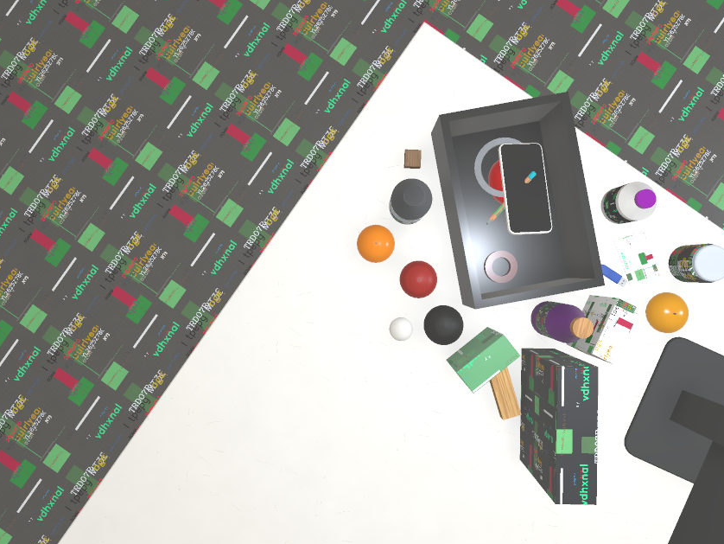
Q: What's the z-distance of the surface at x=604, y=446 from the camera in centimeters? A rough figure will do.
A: 141 cm
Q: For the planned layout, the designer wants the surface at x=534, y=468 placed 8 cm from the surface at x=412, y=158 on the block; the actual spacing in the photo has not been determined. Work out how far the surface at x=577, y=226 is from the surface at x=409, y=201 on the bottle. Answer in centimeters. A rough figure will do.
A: 28 cm
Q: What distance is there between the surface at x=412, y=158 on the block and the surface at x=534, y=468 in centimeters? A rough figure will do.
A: 54 cm
